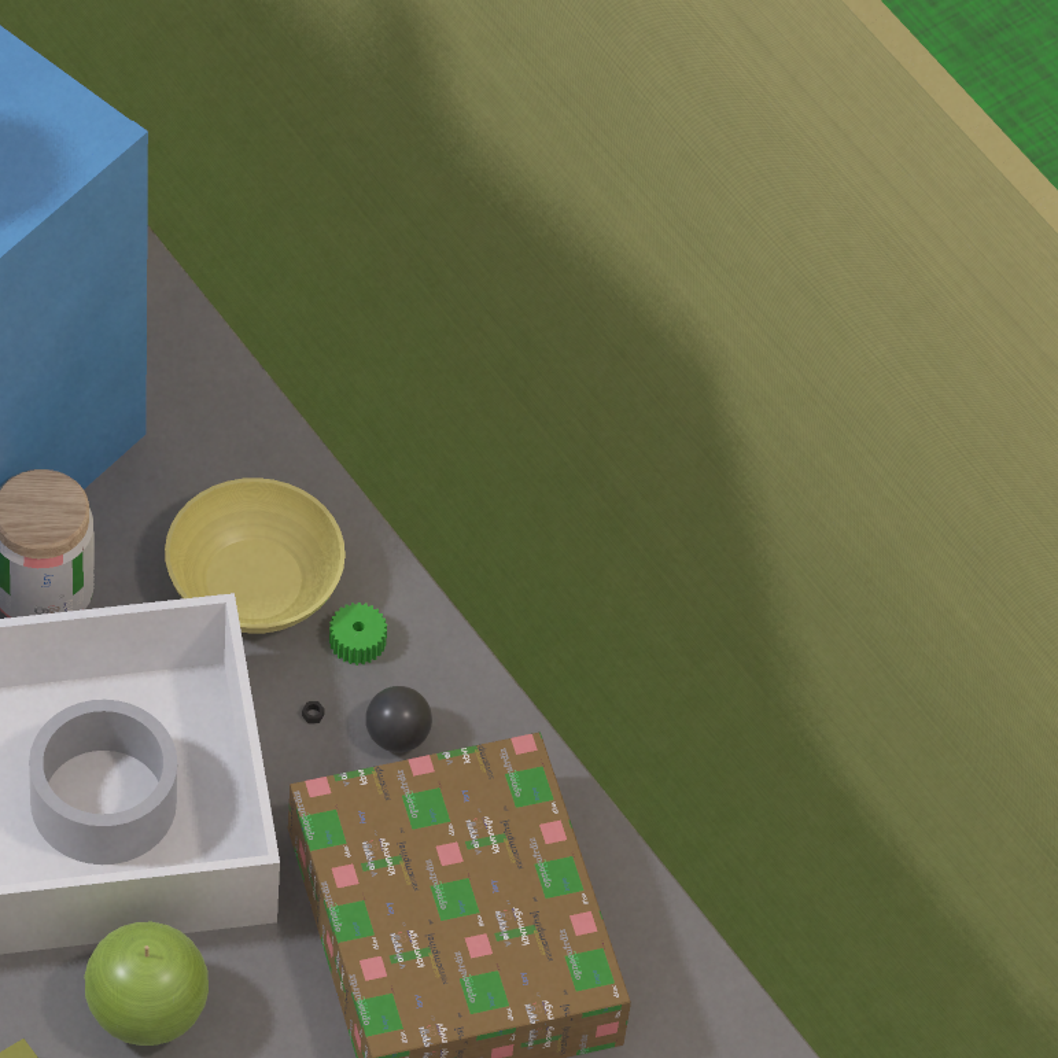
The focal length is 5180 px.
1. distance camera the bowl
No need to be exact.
In camera coordinates, the bowl has a depth of 3.4 metres.
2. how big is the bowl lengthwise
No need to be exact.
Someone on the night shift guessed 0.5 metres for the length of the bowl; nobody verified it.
The true length of the bowl, not its pixel size, is 0.1 metres.
